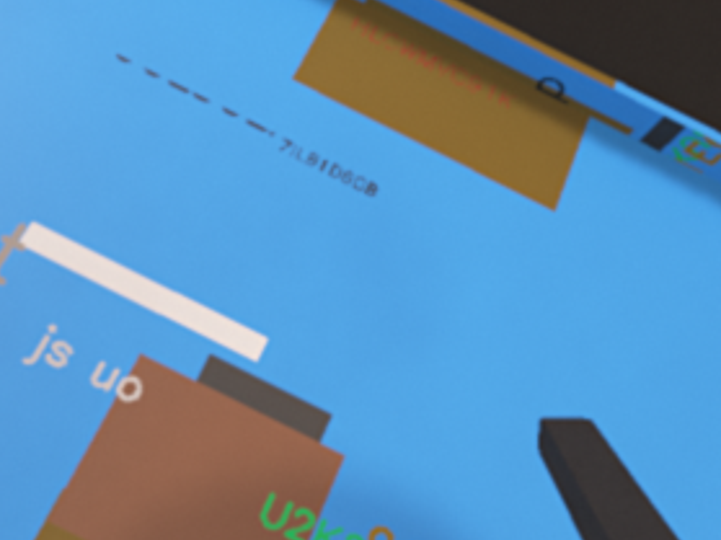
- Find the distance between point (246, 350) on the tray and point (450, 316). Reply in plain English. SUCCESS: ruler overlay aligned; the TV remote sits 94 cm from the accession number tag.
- Point (246, 350) on the tray and point (450, 316) are 3.9 cm apart.
